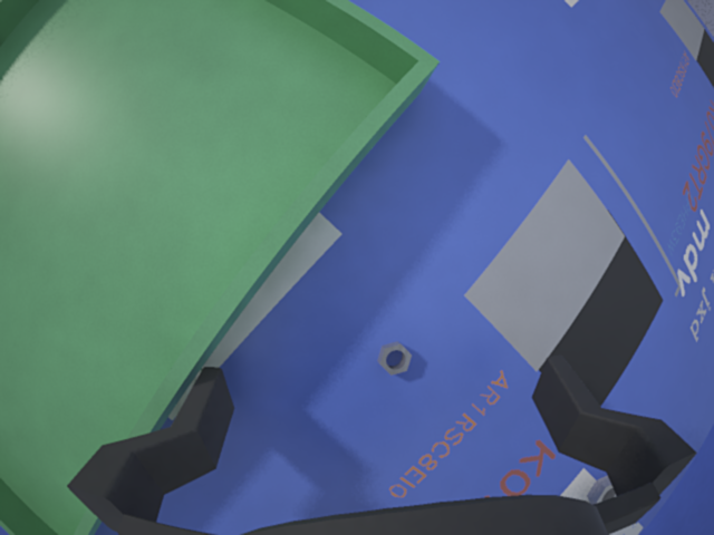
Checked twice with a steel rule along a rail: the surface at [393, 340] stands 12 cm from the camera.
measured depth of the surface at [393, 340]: 12 cm
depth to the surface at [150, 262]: 11 cm
